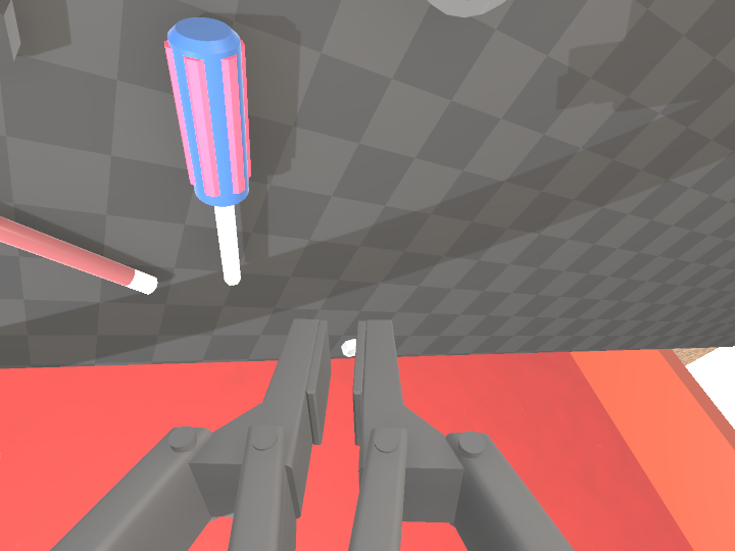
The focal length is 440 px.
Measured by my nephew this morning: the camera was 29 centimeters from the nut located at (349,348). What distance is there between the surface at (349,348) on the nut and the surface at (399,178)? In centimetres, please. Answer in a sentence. From the surface at (349,348) on the nut to the surface at (399,178) it is 13.7cm.
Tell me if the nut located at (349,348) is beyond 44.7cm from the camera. Nope
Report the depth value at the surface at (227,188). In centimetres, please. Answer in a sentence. The surface at (227,188) is at a depth of 14.6cm.
